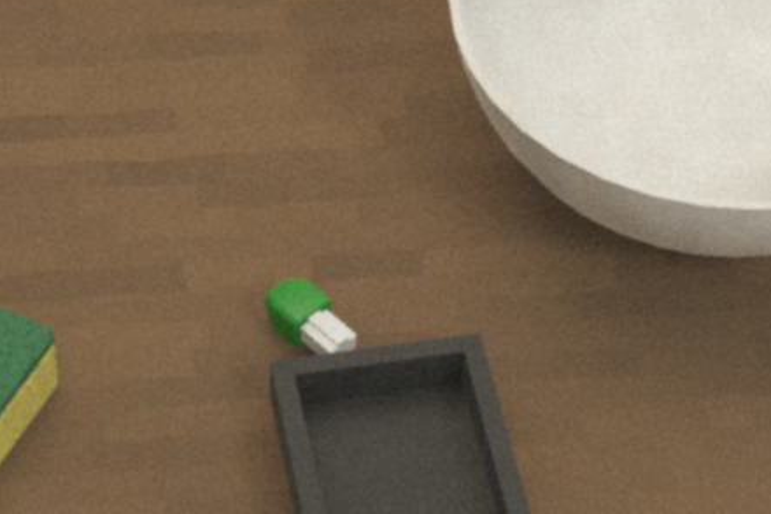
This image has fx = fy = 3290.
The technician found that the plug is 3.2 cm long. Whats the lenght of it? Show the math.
Real size = 3.2 cm (given)
So the length is 3.2 cm.
